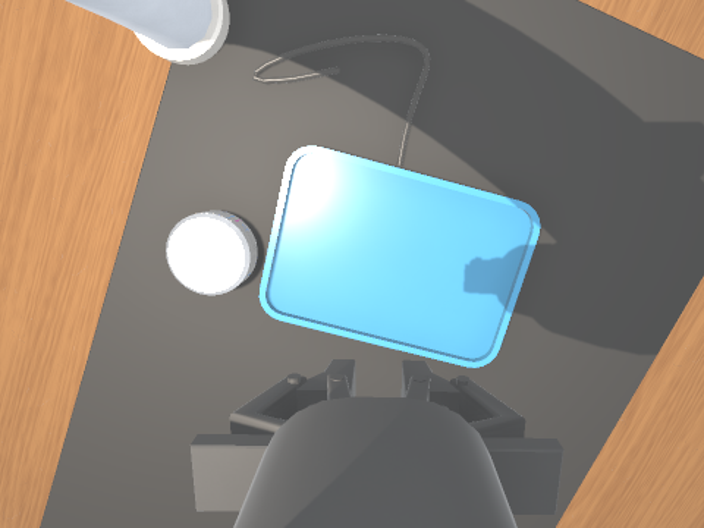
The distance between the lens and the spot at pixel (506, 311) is 457 millimeters.
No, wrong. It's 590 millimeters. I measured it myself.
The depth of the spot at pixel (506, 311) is 590 millimeters.
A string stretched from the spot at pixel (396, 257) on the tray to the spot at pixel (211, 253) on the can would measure 244 millimeters.
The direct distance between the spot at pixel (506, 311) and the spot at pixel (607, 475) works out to 1378 millimeters.
